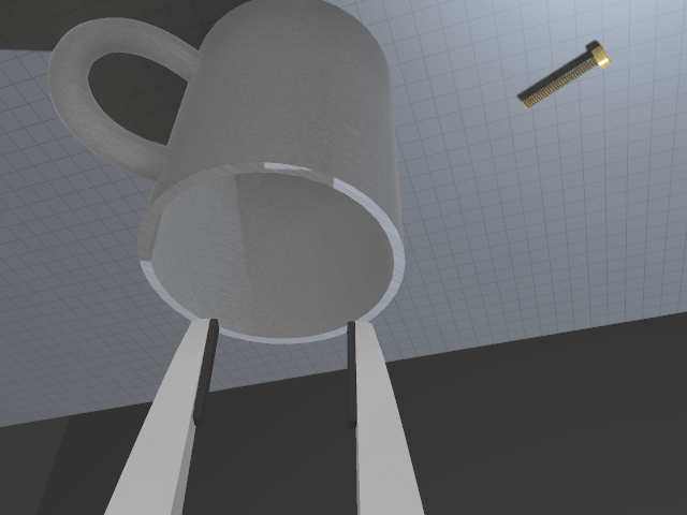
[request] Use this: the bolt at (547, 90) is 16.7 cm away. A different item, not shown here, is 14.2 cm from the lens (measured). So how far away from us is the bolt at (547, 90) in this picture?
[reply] 16.7 cm
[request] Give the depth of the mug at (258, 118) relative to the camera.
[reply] approximately 11.7 cm
